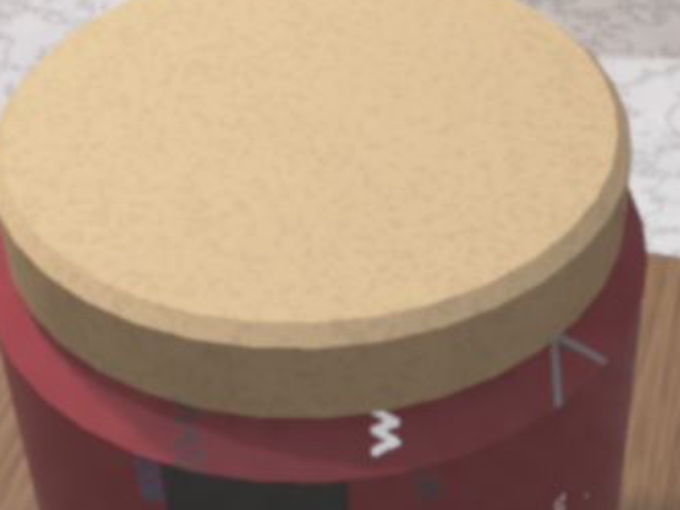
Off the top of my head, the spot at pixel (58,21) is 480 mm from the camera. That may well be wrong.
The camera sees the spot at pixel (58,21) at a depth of 1731 mm.
